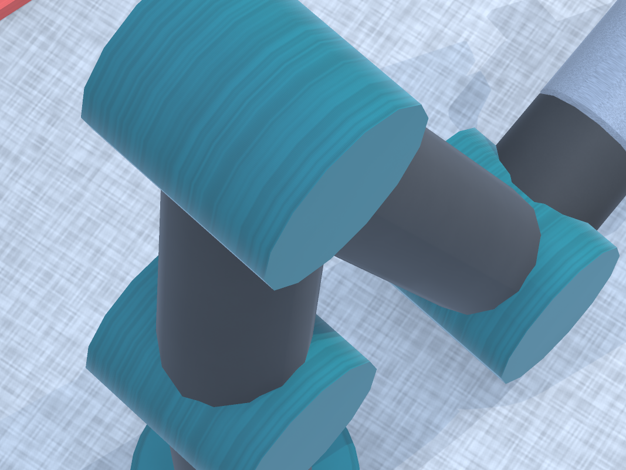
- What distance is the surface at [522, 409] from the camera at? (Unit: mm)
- 1281 mm
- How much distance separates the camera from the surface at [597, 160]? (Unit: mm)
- 1224 mm
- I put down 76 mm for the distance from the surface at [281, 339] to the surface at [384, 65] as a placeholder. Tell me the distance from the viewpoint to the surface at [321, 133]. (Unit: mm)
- 879 mm
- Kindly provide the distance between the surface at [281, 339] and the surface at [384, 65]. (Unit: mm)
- 354 mm
